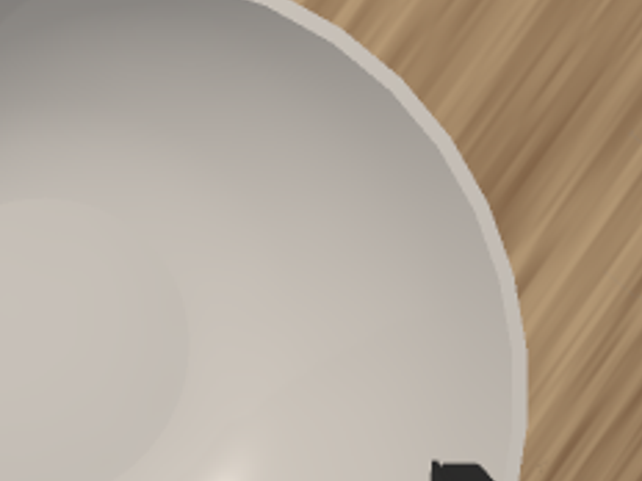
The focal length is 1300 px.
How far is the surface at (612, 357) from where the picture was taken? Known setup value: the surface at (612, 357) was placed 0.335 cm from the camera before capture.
About 0.335 meters, going by the photo. Is 0.335 cm a typo?
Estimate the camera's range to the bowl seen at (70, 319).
0.278 meters
